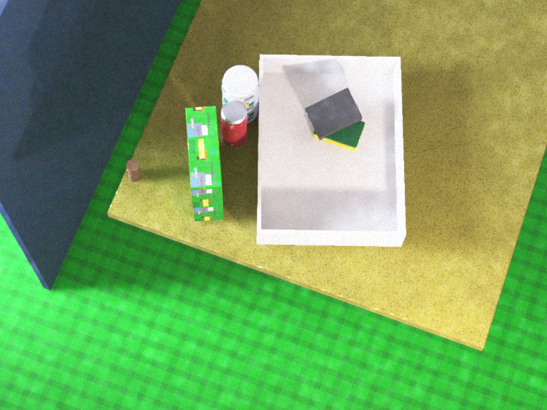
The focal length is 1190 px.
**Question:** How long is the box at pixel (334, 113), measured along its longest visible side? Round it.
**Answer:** 10 cm

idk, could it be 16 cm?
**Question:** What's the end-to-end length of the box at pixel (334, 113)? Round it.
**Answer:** 10 cm

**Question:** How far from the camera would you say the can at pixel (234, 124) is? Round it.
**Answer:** 241 cm

